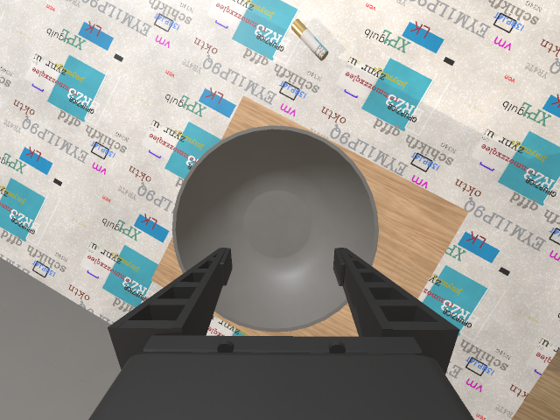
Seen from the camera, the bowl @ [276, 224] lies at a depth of 24 cm.
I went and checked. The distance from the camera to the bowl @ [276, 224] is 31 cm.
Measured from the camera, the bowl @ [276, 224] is 31 cm away.
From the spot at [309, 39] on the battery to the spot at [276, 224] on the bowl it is 23 cm.
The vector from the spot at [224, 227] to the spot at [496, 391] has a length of 41 cm.
